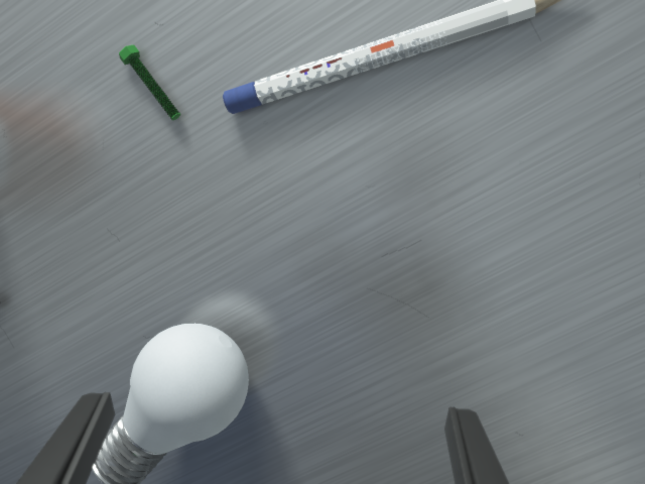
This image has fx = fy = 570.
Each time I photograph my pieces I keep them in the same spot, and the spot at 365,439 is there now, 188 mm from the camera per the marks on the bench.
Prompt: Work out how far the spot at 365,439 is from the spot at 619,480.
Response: It comes to 79 mm.

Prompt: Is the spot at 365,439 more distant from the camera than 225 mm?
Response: No

